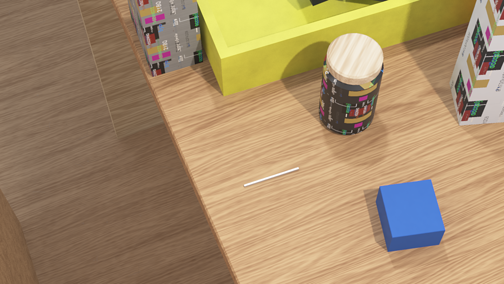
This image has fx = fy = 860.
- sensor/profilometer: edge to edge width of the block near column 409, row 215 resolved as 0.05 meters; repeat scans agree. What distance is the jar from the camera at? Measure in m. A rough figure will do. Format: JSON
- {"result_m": 0.71}
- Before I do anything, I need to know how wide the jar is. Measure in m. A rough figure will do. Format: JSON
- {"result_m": 0.05}
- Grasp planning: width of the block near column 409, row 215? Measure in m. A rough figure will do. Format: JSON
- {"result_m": 0.05}
